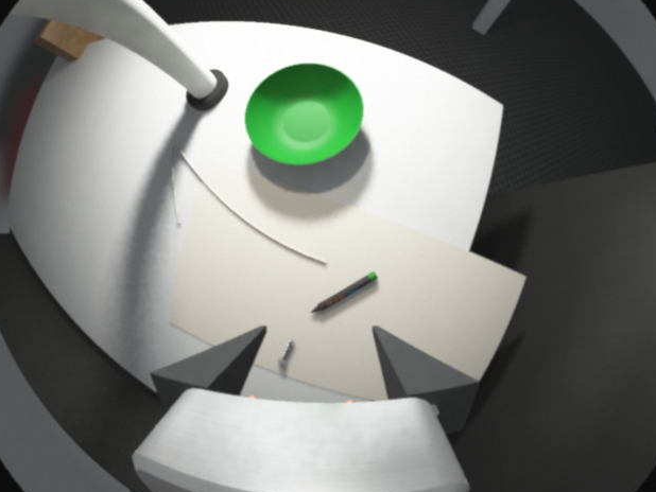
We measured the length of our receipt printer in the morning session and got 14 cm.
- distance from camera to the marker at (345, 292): 37.5 cm
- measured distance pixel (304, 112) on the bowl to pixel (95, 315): 71.4 cm
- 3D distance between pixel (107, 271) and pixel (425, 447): 65.8 cm
